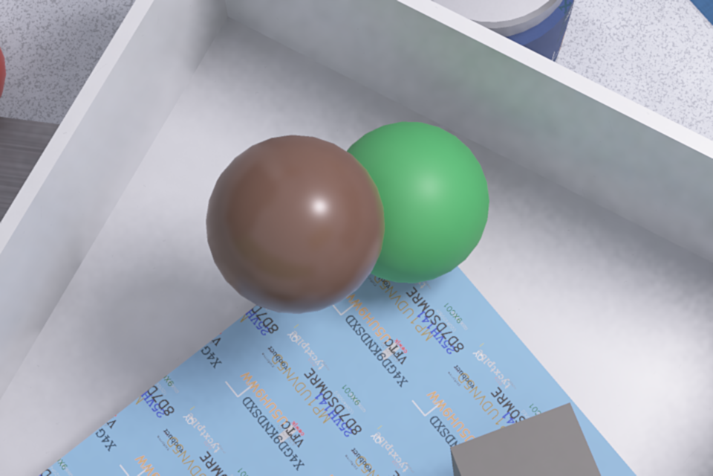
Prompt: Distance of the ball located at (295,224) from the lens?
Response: That's 0.733 metres.

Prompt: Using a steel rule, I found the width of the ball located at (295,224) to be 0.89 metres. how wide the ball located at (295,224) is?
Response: Roughly 0.068 metres. The 0.89 metres figure must have the wrong number or unit.

